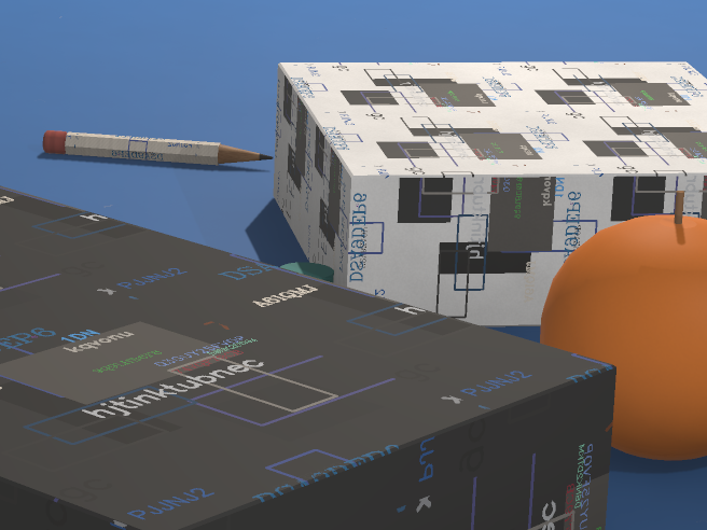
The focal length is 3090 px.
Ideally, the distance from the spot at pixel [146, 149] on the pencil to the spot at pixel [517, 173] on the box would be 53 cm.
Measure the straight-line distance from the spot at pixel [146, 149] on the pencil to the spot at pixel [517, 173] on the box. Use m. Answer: Approximately 0.252 metres.
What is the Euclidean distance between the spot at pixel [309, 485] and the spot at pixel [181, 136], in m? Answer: Approximately 0.562 metres.
